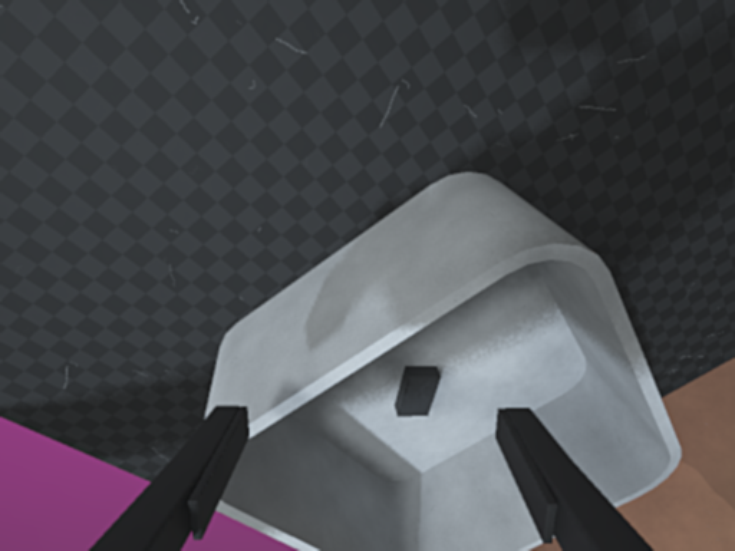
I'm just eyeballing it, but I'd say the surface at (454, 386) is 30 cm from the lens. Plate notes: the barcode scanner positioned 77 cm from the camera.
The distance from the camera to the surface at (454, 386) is 27.7 cm.
